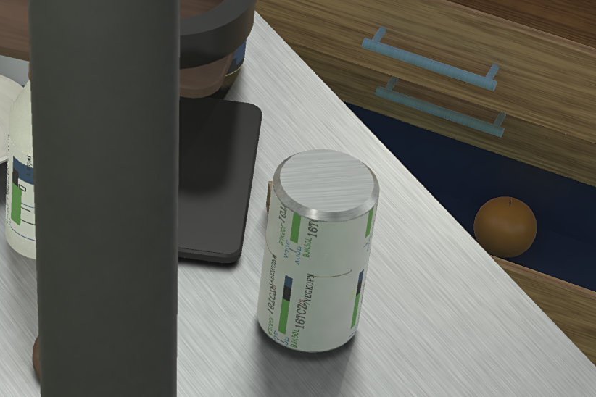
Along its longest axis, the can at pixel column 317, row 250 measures 0.13m.
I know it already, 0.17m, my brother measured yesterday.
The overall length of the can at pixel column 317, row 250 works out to 0.17m.
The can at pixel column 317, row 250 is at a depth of 2.05m.
